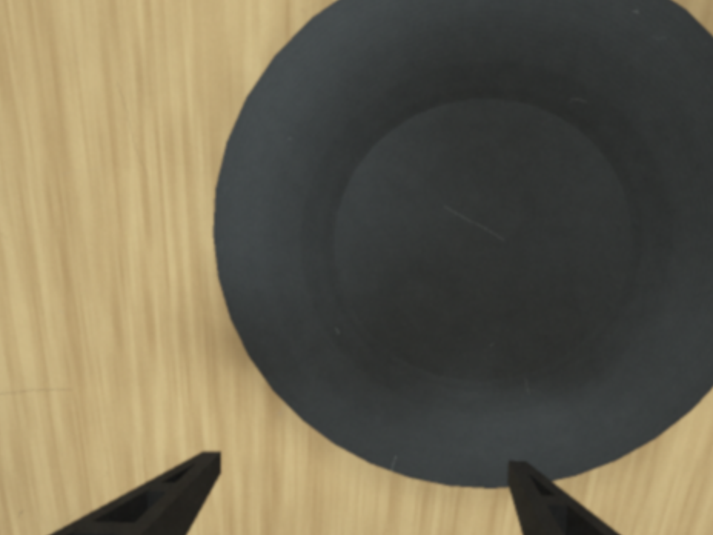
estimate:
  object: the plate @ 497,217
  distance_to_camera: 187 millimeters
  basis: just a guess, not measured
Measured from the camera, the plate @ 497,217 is 154 millimeters away.
